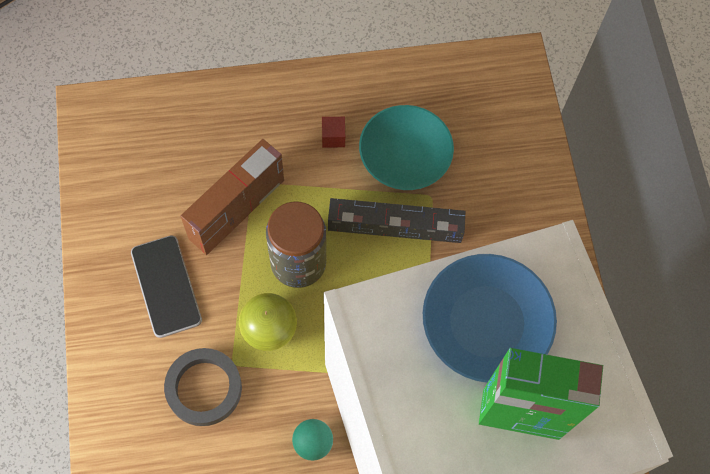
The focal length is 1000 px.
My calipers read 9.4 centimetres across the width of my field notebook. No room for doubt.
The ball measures 5.5 centimetres across.
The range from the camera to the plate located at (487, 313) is 113.3 centimetres.
